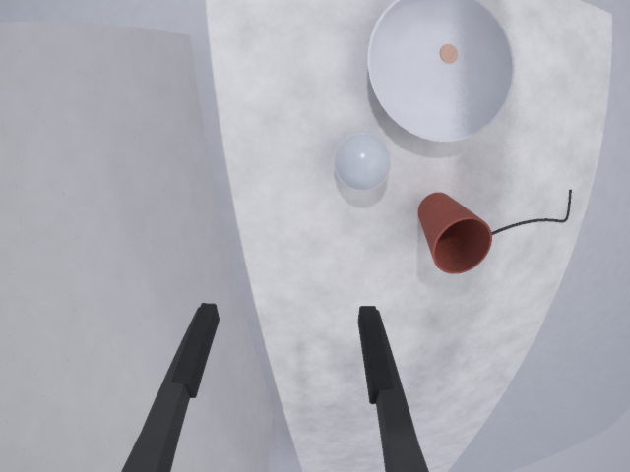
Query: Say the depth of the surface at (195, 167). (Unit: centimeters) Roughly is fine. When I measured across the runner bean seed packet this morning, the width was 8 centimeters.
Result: 89
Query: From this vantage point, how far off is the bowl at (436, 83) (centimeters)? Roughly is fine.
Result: 34
